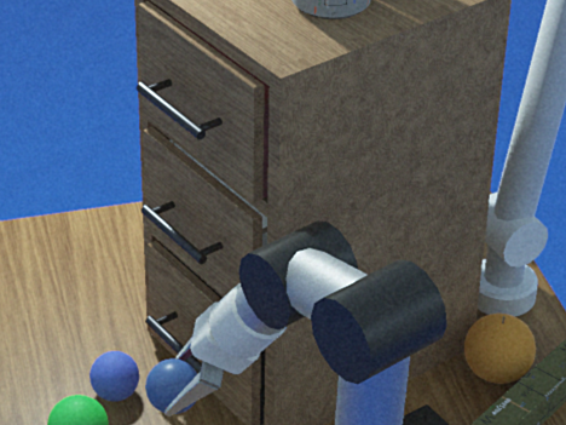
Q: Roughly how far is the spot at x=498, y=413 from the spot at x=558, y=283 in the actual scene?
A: 1.35 metres.
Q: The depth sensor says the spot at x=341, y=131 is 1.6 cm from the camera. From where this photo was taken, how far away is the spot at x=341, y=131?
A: Roughly 1.6 metres. The 1.6 cm figure must have the wrong number or unit.
